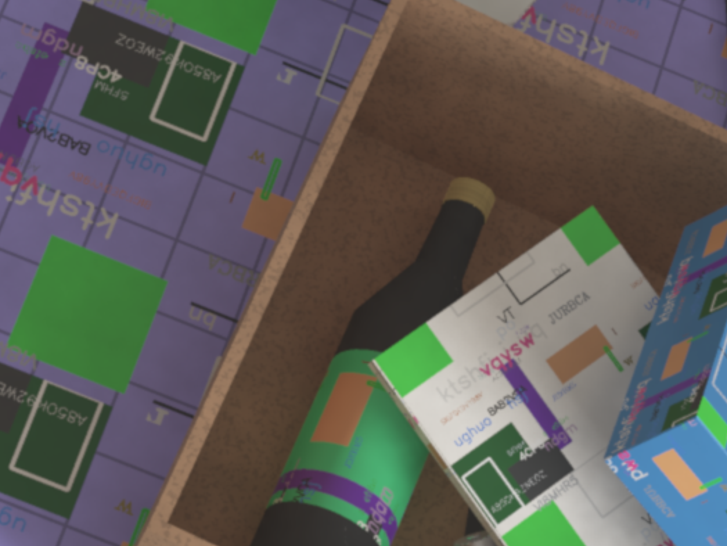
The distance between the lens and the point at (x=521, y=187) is 2.17 m.
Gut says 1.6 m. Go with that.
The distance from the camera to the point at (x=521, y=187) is 2.17 m.
